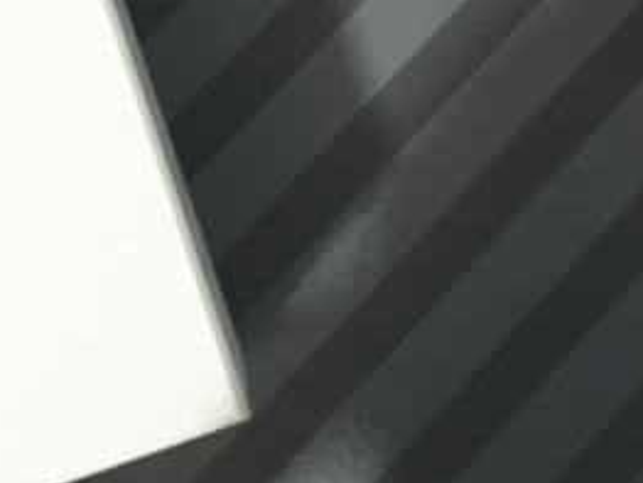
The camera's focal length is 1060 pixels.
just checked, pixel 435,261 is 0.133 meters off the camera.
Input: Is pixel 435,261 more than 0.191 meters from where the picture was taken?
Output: No.
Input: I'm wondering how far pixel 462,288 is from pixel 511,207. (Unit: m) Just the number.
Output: 0.012
